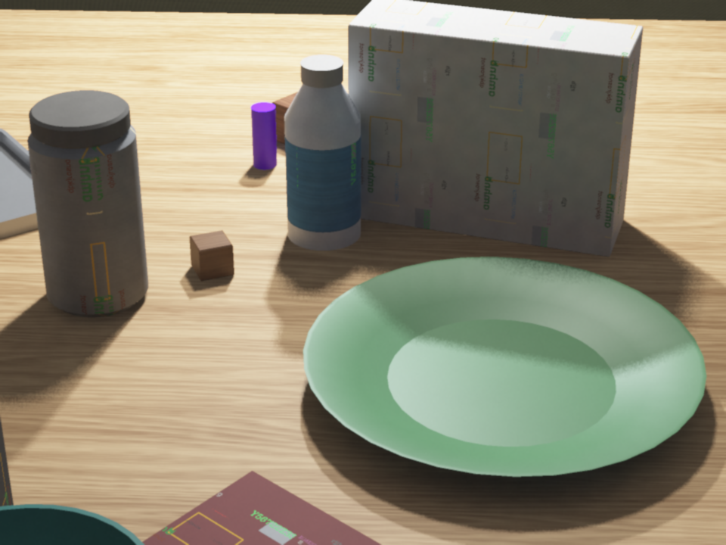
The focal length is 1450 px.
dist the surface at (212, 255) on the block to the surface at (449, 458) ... 0.277 meters
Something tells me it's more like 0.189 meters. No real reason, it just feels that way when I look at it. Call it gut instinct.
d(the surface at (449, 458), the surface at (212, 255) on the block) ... 0.277 meters
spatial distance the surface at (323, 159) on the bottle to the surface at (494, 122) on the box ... 0.125 meters
